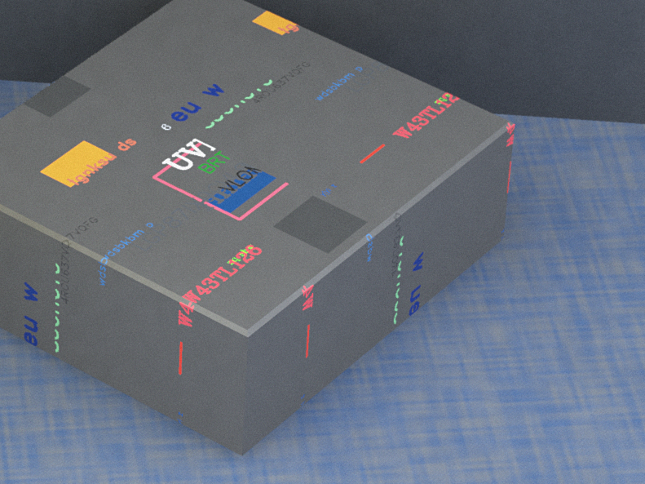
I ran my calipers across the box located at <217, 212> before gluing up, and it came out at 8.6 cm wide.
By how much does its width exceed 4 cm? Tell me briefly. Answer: It works out to 4.6 cm.
